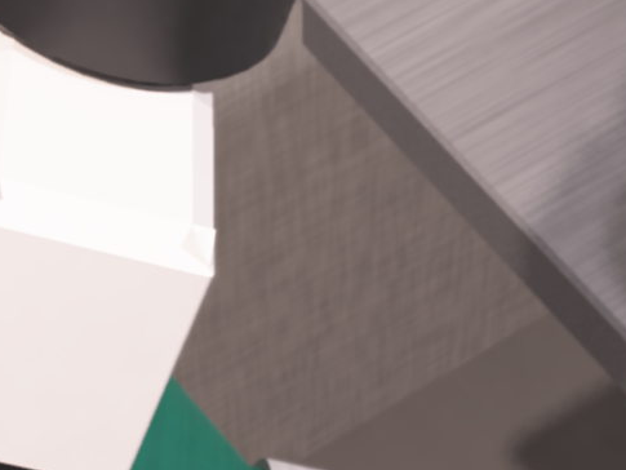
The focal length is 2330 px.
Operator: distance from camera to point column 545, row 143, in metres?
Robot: 0.749 metres
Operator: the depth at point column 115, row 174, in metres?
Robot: 0.338 metres
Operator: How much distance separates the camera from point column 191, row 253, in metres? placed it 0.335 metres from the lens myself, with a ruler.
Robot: 0.335 metres
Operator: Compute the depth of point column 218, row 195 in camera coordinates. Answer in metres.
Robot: 1.338 metres
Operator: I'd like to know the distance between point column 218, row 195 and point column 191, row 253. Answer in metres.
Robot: 1.004 metres
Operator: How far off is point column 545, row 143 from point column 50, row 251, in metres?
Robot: 0.433 metres
